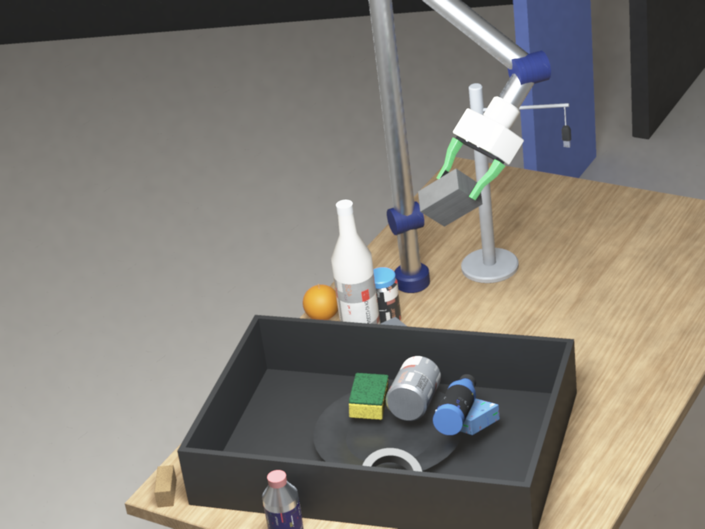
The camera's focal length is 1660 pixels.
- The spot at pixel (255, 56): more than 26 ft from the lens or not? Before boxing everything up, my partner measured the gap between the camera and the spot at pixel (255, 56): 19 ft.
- No.
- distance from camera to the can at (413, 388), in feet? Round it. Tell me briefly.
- Depth: 9 ft.
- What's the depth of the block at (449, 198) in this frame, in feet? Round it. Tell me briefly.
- The depth is 9 ft.
